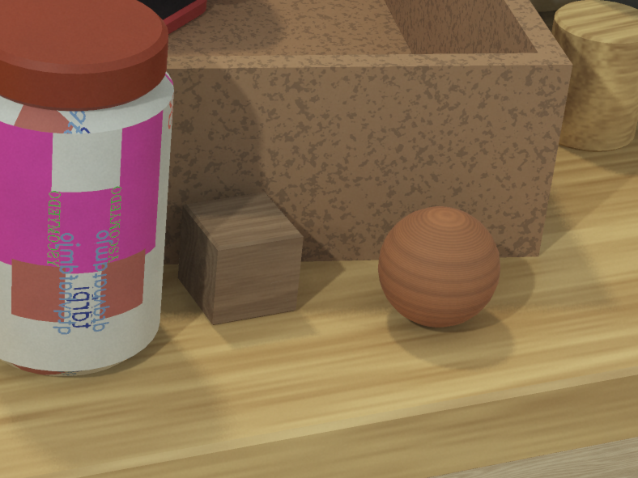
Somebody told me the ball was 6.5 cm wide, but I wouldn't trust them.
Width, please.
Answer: 3.9 cm, roughly.
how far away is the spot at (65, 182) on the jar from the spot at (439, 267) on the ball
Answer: My estimate is 13.1 cm.
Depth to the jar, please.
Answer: 58.7 cm, roughly.
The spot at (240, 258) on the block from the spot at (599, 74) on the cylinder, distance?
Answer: Close to 19.2 cm.
